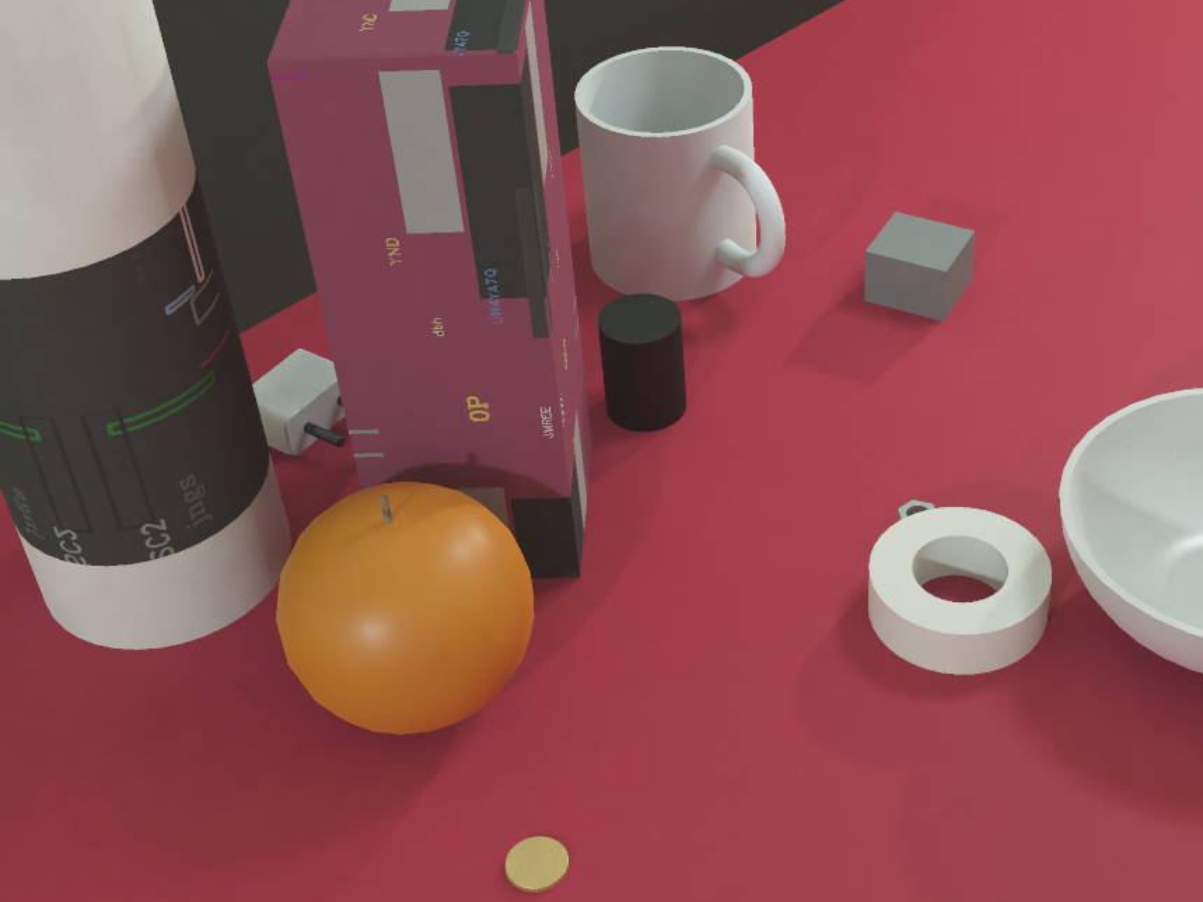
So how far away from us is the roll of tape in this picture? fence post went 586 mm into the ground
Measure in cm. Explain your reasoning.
True size ~ 5.9 cm
Endpoints: (868, 591), (1049, 591)
Apparent size = 1049 - 868 = 181 px
Focal length ~ 1840 px
Distance from the camera = focal length * true size / apparent size = 1840 * 5.9 / 181 = 60.0 cm
